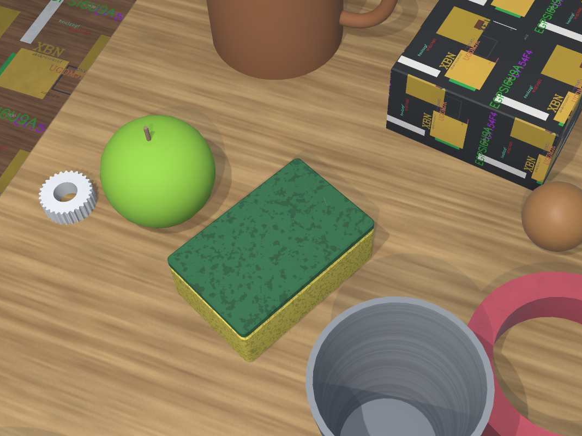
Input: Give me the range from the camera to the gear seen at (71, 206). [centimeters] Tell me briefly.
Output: The z-distance from the camera to the gear seen at (71, 206) is 50.8 cm.
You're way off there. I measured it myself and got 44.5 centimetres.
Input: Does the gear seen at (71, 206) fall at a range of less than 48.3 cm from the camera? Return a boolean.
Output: True
